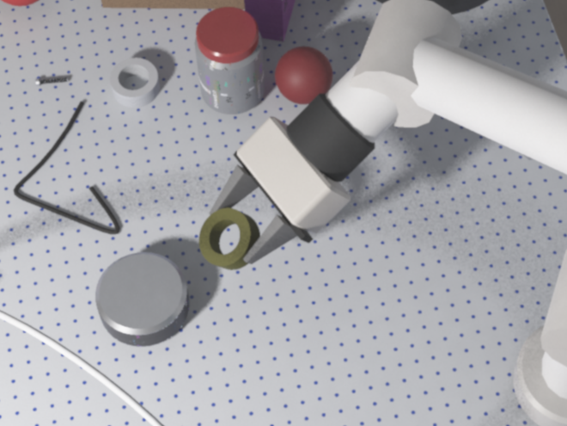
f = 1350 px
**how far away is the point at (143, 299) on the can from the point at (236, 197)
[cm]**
12.8 cm

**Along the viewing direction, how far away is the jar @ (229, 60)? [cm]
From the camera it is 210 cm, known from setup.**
210 cm

